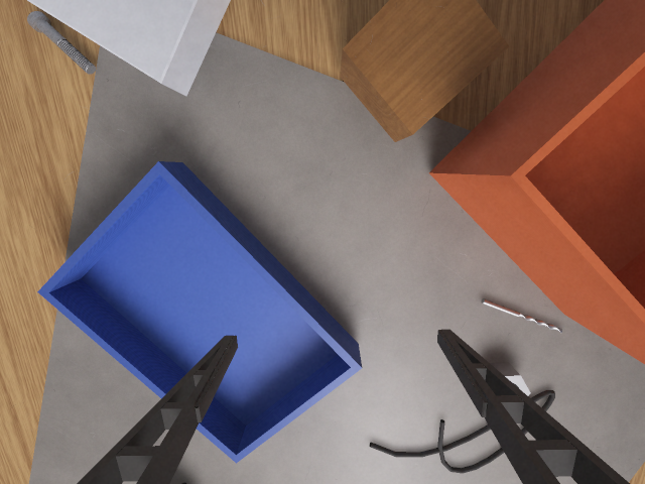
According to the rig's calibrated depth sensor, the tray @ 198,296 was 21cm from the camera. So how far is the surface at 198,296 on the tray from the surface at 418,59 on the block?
19cm

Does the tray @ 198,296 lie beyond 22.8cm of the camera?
nope

